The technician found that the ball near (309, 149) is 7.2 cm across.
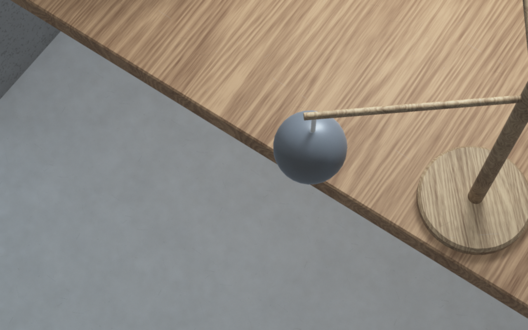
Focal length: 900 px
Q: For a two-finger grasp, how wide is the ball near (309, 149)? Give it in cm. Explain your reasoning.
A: Physical span = 7.2 cm (as stated)
There's nothing to calculate: the width is 7.2 cm.
